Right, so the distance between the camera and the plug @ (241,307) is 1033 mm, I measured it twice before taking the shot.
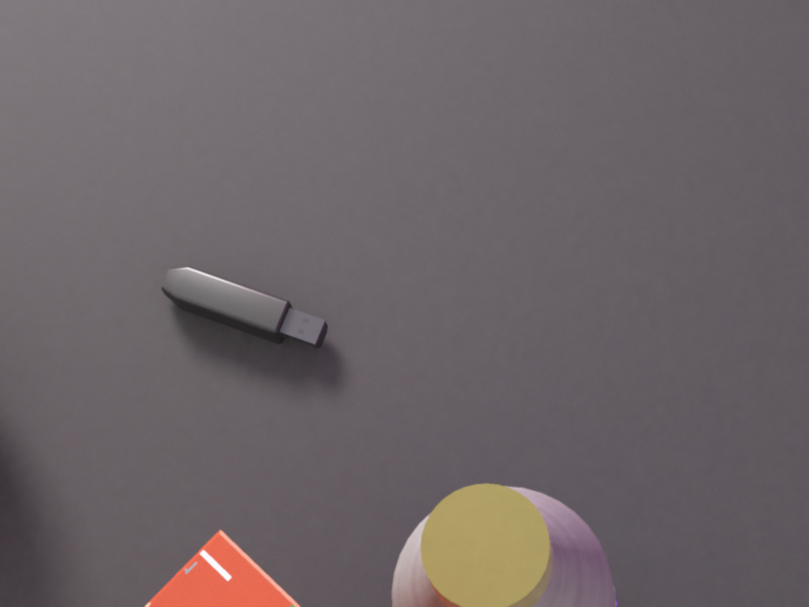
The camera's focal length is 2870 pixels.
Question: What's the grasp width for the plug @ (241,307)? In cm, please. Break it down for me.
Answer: Distance from the camera ≈ 103.3 cm, as given
Edge pixels: (237, 329), (251, 288)
Apparent size = √((251 − 237)² + (329 − 288)²) = 43 px
Real size = distance from the camera × apparent size ÷ focal length = 103.3 × 43 ÷ 2870 = 1.5 cm
